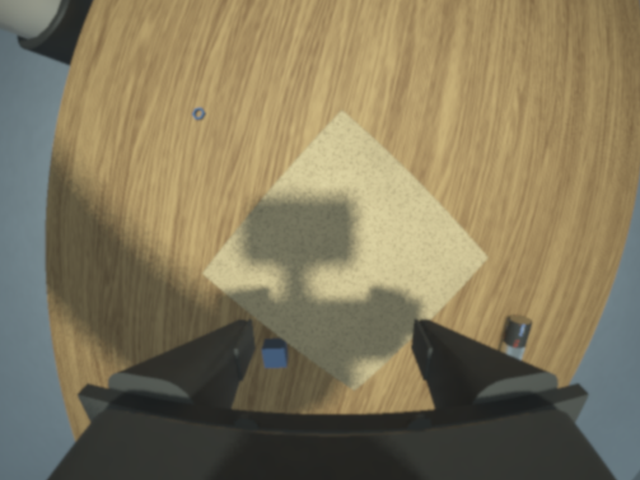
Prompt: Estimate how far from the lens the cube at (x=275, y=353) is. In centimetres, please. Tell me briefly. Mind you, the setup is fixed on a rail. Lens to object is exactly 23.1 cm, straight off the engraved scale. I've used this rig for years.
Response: Using the given value, 23.1 cm.

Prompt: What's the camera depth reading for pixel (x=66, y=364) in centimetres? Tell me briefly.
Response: It's 25.5 cm away.

